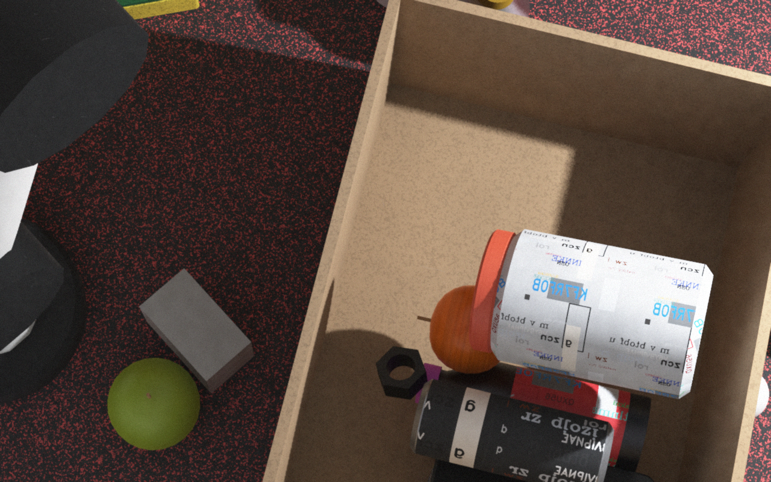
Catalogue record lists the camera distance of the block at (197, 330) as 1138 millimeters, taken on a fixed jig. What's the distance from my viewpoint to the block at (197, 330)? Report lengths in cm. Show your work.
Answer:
Depth: about 113.8 cm (as stated)
There's nothing to calculate: the depth is 113.8 cm.
